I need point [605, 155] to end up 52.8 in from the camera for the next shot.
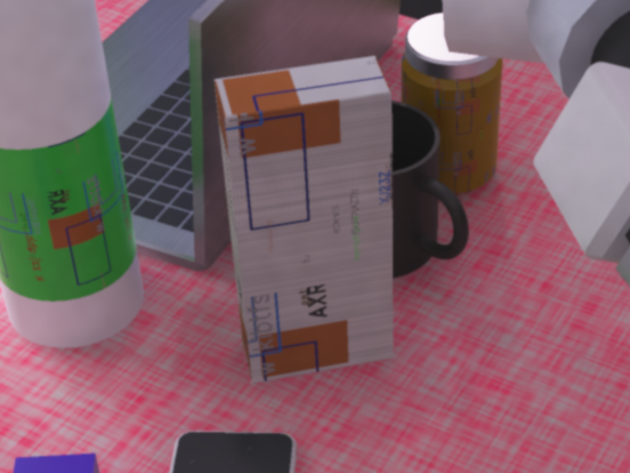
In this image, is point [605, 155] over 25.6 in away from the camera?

no

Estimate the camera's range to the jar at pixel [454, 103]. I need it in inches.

roughly 36 in

